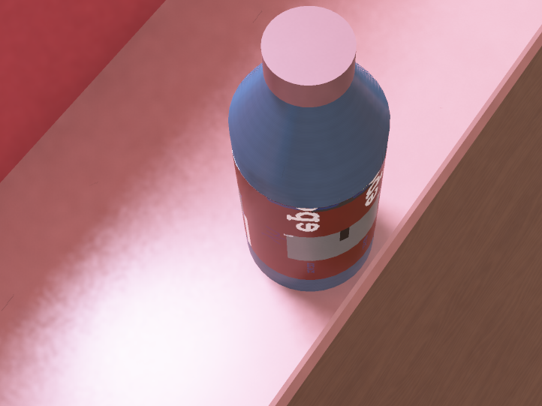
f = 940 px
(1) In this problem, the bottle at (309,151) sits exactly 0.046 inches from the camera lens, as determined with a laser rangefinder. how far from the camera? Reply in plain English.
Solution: 0.046 inches can't be right. It looks like about 12.3 inches.
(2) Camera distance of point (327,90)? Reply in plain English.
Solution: 11.5 inches.
